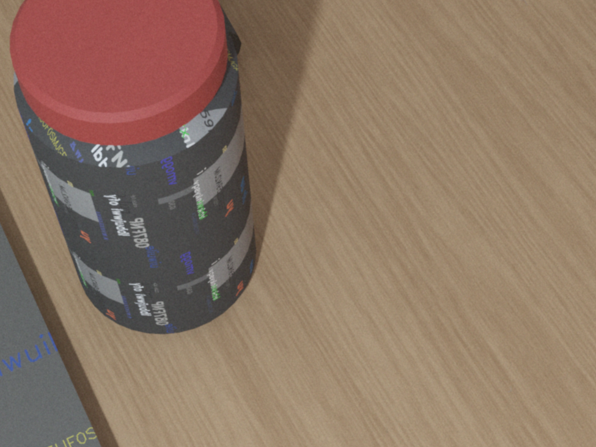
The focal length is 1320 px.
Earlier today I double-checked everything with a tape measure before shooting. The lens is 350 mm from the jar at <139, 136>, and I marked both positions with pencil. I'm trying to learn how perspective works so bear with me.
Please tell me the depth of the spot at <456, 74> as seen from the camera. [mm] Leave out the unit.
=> 509
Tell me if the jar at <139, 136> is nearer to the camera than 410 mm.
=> Yes
